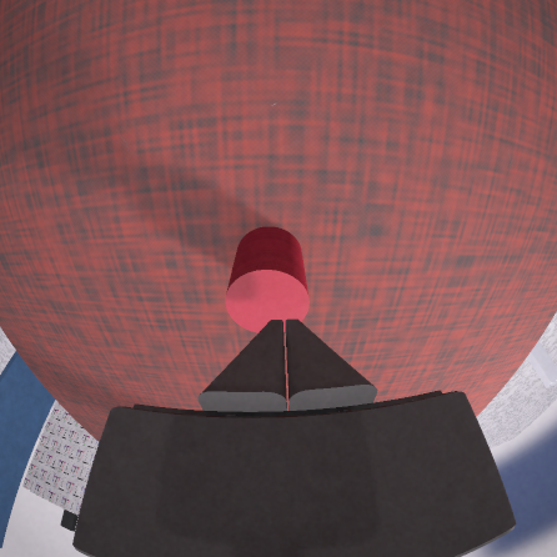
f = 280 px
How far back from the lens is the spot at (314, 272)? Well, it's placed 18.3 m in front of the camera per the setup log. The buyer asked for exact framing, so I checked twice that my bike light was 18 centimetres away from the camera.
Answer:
It looks closer to 18.3 centimetres, so I'd double-check that 18.3 m.
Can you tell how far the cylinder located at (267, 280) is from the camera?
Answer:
about 12.8 centimetres
